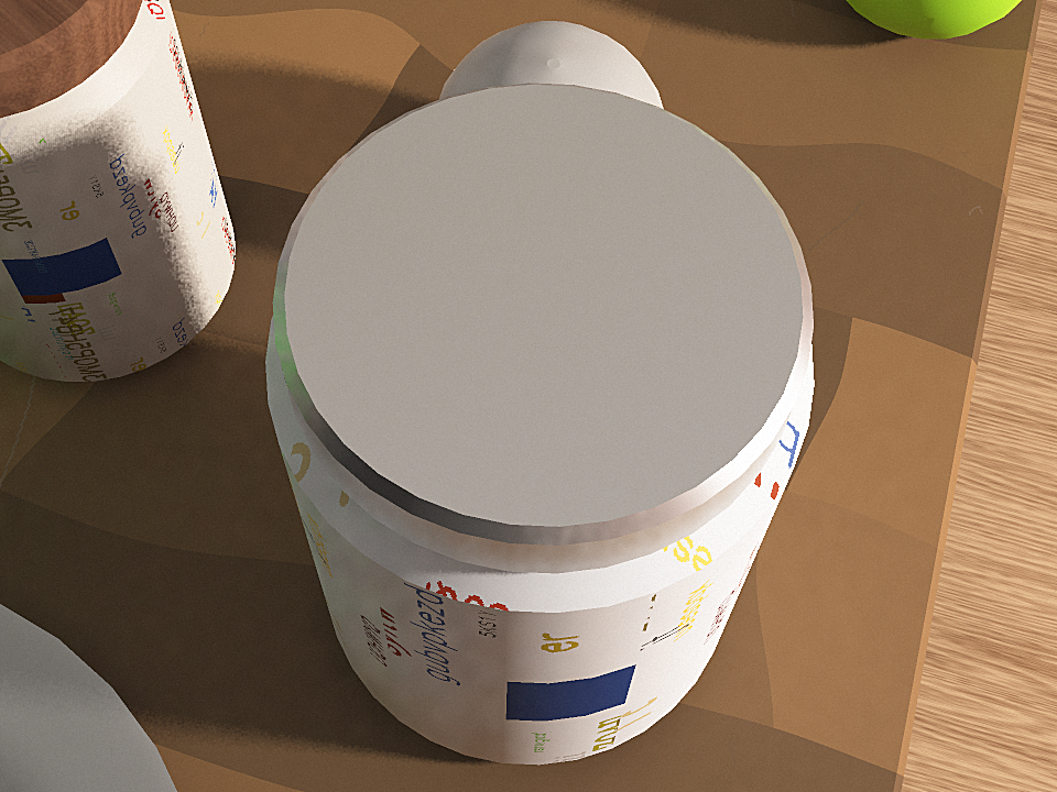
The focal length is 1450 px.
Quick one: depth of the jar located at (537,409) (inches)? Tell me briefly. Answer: 8.3 in.
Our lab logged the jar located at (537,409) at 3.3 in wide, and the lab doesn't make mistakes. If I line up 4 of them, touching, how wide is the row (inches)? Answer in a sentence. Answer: It works out to 13.2 in.
